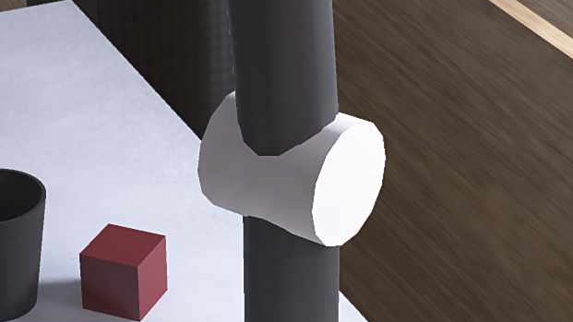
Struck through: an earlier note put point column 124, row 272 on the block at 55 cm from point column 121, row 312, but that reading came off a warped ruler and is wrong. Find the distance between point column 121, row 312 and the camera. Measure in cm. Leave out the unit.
139.1
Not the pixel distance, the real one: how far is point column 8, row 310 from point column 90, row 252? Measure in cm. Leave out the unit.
7.6
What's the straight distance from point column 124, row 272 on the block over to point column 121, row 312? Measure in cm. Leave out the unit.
3.7
